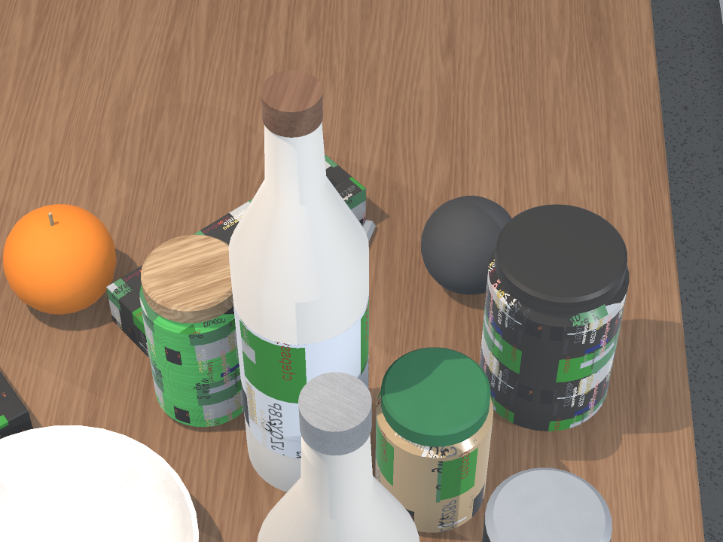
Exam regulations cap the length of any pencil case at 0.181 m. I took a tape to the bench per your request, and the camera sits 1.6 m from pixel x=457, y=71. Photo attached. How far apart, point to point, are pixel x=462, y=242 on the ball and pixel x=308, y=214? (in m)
0.313 m.

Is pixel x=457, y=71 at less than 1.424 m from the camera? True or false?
False.

